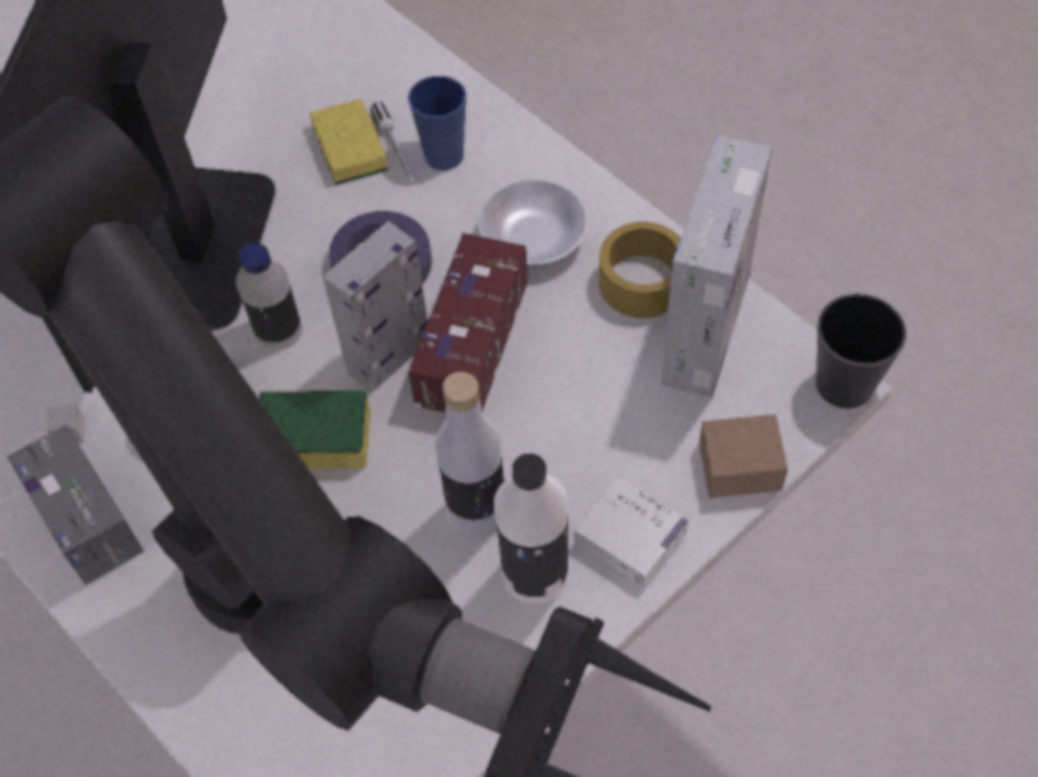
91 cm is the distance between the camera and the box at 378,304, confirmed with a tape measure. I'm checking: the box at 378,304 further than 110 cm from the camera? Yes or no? No.
